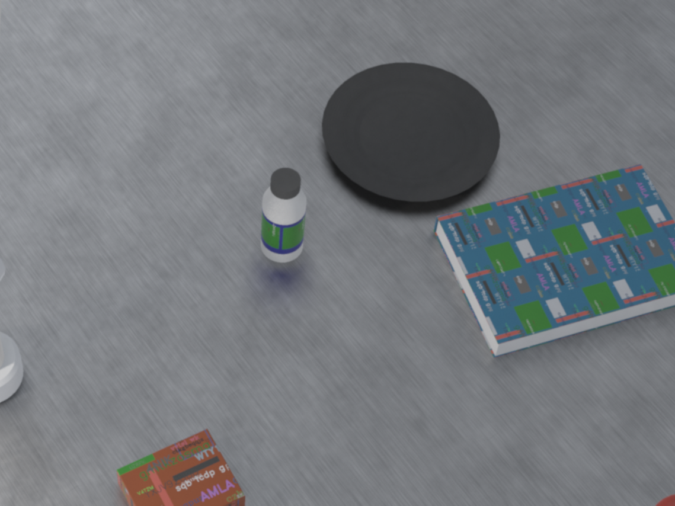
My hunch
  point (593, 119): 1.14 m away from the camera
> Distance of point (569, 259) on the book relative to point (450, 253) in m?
My estimate is 0.12 m.
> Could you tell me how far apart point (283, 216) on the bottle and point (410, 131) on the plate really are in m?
Just about 0.24 m.
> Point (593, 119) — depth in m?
Roughly 1.67 m from the viewpoint.
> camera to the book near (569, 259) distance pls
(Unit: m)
Estimated at 1.53 m.
